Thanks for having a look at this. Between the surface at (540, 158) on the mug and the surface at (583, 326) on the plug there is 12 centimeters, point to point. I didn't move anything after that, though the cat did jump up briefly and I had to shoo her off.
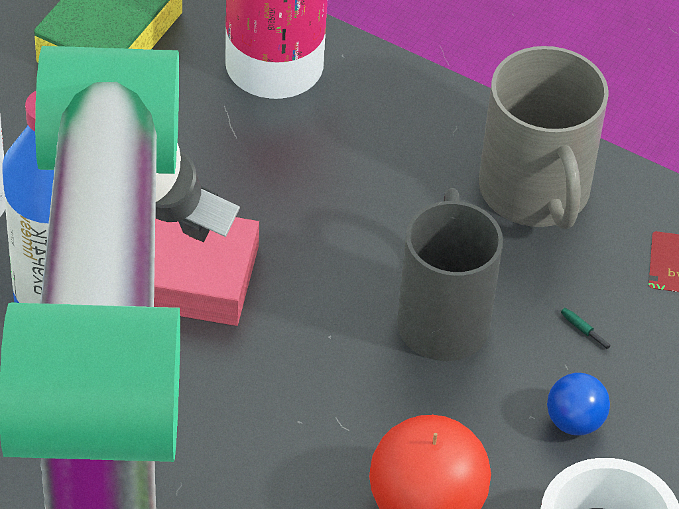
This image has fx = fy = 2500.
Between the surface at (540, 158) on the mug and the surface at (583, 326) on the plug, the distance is 12 centimeters.
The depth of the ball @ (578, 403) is 163.9 centimeters.
